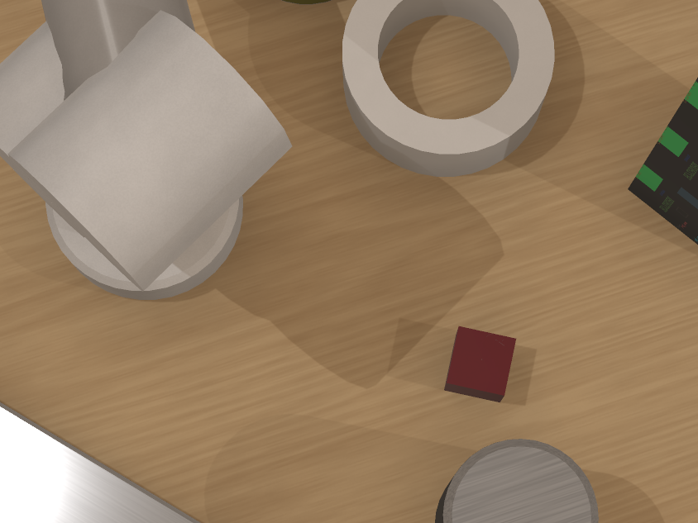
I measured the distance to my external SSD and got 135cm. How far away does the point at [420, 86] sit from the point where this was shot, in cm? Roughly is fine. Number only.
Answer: 94
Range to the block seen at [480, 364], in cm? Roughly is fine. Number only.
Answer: 88
